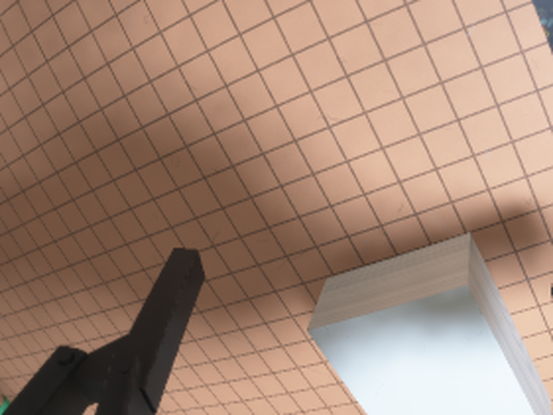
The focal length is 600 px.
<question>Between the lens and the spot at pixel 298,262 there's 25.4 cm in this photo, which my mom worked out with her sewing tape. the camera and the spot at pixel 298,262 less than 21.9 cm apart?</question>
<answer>no</answer>
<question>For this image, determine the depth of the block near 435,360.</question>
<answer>21.5 cm</answer>
